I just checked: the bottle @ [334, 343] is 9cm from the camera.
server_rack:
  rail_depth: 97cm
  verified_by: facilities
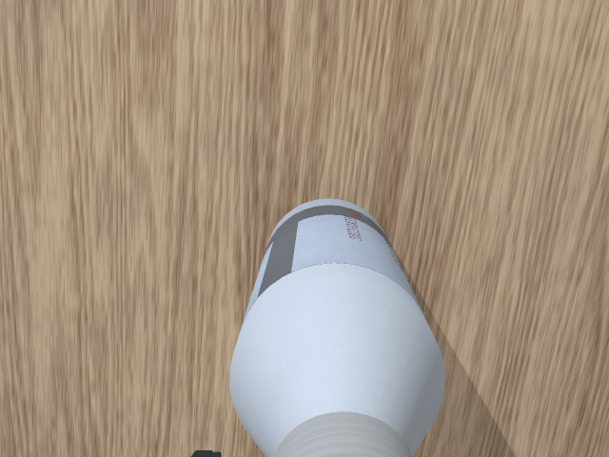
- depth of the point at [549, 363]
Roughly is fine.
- roughly 19cm
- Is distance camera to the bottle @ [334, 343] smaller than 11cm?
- yes
